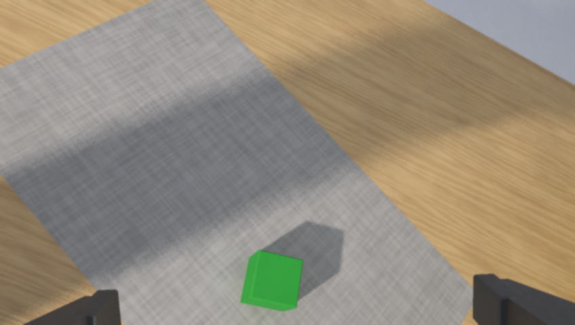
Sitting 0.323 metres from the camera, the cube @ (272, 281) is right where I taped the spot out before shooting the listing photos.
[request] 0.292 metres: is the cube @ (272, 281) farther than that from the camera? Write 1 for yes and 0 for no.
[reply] 1
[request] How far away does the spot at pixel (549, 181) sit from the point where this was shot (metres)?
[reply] 0.515 metres.
